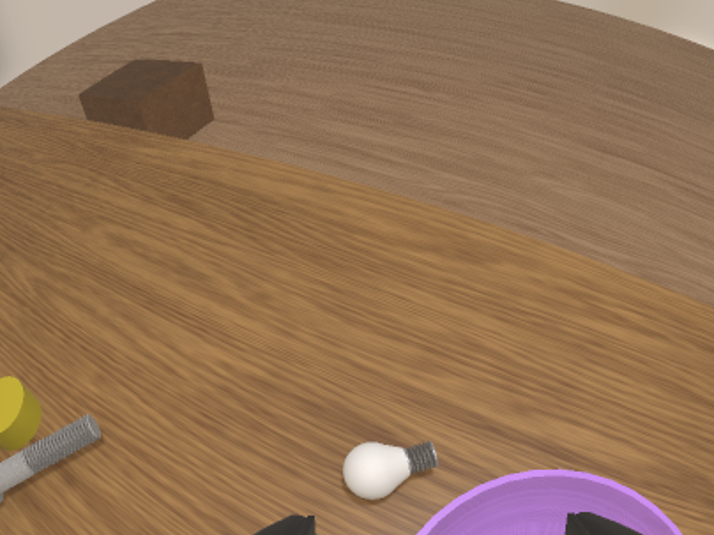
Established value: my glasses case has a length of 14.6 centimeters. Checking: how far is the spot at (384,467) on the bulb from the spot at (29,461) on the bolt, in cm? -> 20.1 centimeters.
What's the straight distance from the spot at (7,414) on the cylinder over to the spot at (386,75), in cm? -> 250.2 centimeters.
